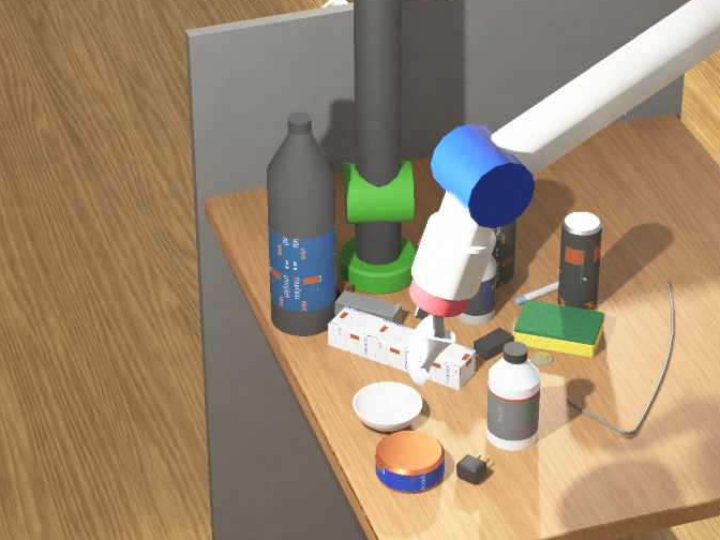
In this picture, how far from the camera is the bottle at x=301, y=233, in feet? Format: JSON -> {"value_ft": 10.1}
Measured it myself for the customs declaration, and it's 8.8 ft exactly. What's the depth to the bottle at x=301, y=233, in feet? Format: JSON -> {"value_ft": 8.8}
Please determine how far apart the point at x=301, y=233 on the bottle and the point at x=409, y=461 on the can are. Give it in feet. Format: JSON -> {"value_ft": 1}
